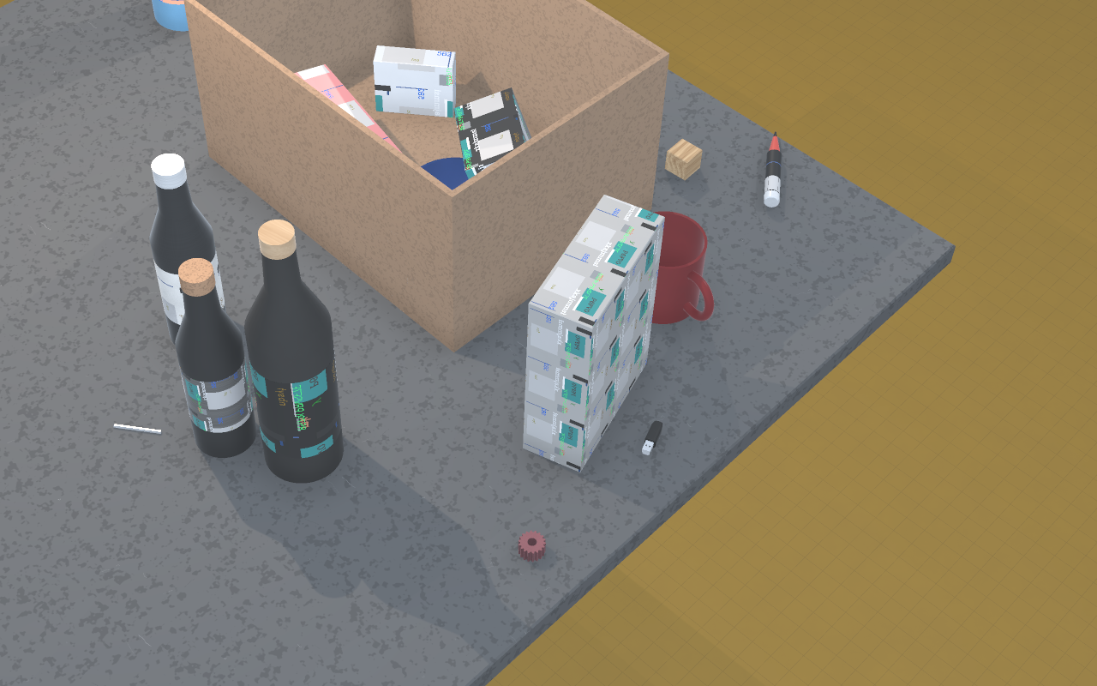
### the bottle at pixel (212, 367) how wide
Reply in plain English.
Width-wise, the bottle at pixel (212, 367) comes in at 0.2 ft.

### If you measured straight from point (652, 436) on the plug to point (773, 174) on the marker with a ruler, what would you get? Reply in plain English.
The segment joining point (652, 436) on the plug and point (773, 174) on the marker has a length of 1.3 ft.

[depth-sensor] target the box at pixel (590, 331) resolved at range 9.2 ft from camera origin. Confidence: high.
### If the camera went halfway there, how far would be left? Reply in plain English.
That comes to 4.6 ft.

